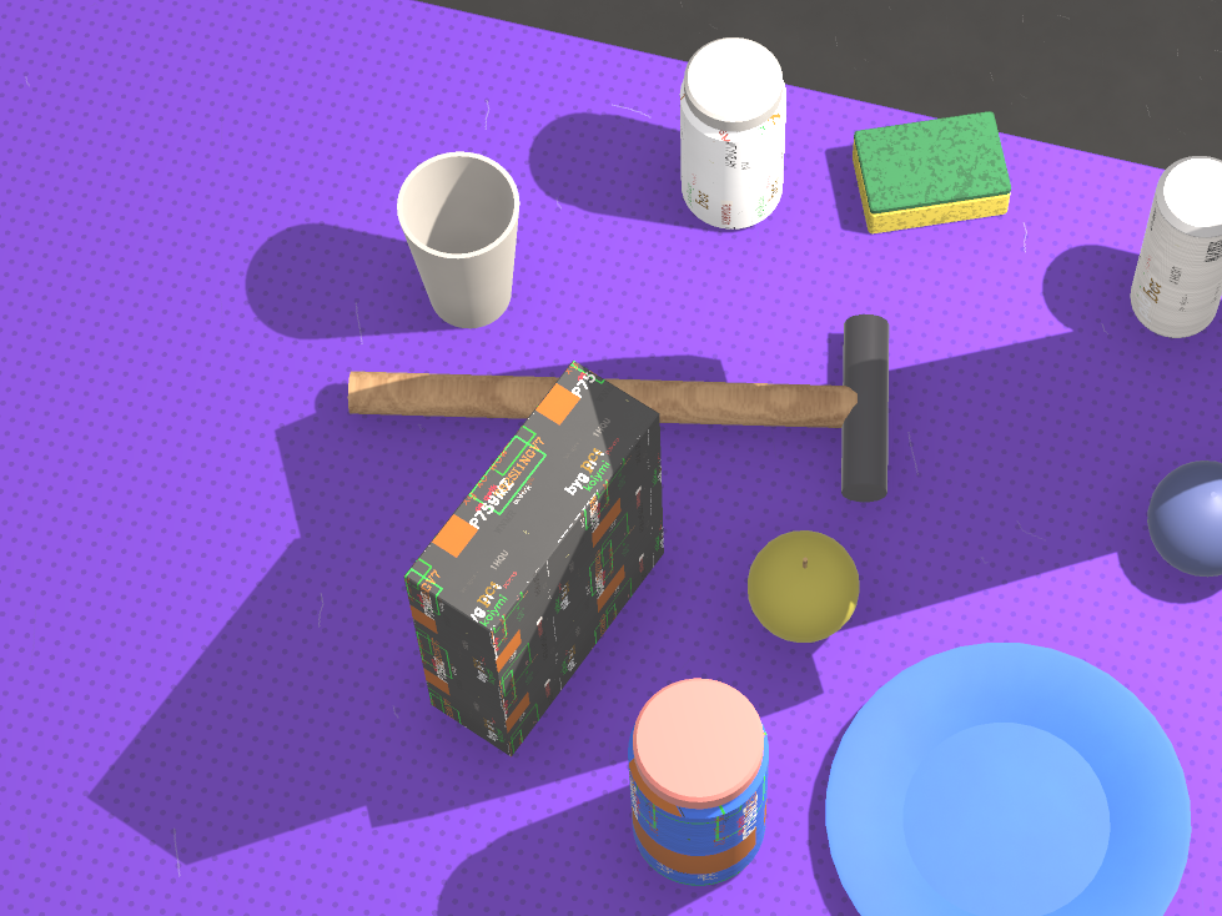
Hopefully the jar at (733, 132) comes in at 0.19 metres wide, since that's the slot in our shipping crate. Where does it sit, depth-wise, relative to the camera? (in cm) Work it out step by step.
Real span ≈ 6.0 cm
Edges: (680, 133), (784, 133)
Span in the image = 784 − 680 = 104 px
Focal length ≈ 3300 px
Depth = focal length × real span ÷ span in the image = 3300 × 6.0 ÷ 104 = 190.4 cm
